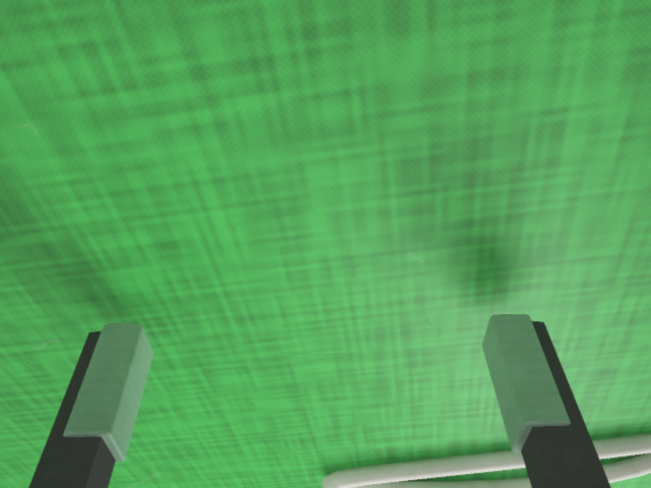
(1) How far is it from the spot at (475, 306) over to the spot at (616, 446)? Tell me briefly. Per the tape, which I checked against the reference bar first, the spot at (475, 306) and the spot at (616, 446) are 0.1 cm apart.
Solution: 0.1 cm can't be right. It looks like about 0.1 m.
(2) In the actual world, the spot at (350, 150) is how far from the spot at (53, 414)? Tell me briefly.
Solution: It comes to 0.144 m.
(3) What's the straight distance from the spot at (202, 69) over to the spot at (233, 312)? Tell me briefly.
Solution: Approximately 0.071 m.
